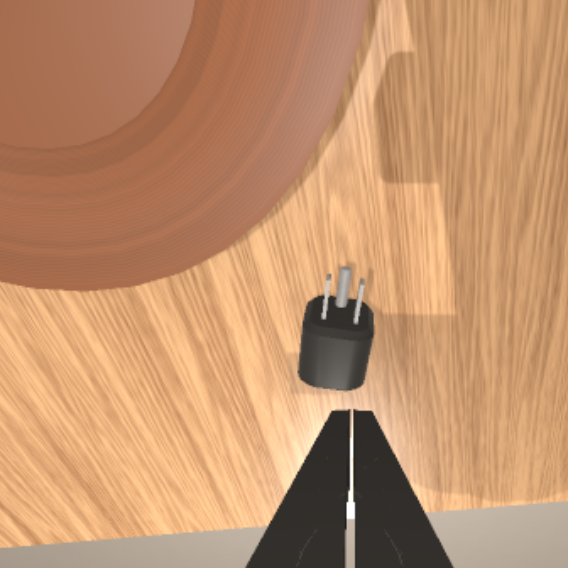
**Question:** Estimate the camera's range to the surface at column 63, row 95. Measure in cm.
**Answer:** 17

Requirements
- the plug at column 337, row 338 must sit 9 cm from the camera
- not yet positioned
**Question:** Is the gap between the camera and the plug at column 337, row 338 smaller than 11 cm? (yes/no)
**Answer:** No.

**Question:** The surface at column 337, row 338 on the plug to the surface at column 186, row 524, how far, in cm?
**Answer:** 20

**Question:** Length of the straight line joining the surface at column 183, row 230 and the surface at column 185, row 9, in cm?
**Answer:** 7

